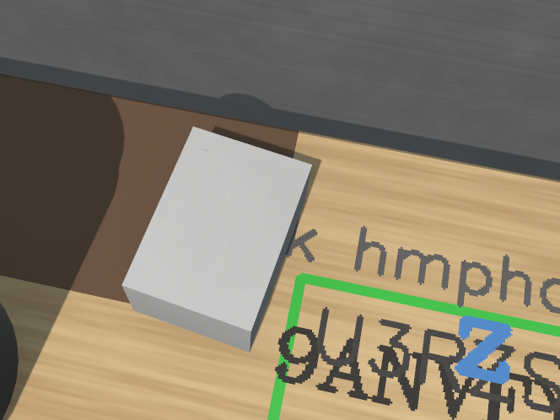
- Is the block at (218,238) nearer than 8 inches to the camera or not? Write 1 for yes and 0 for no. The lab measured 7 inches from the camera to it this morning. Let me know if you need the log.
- 1
